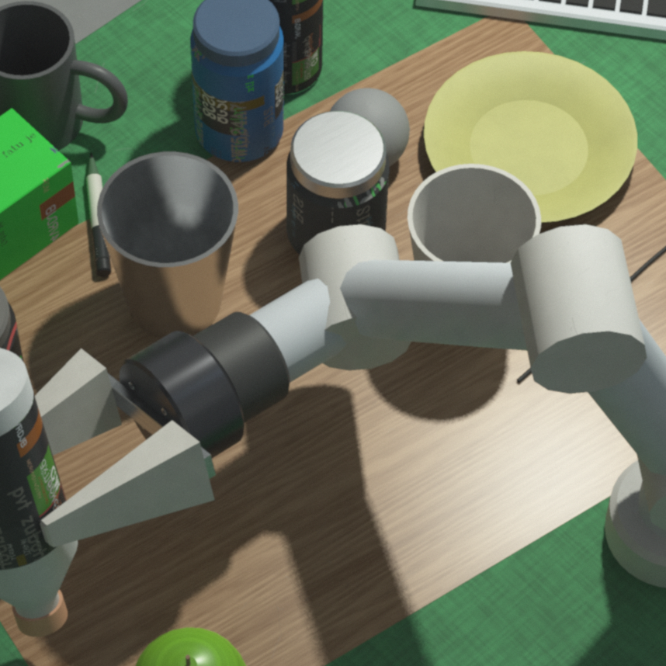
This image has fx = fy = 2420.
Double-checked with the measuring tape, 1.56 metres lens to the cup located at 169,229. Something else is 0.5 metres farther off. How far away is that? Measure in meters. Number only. 2.06
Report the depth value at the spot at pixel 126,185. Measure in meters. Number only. 1.51
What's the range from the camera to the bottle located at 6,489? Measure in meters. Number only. 1.31
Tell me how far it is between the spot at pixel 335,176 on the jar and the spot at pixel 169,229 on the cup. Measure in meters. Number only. 0.12
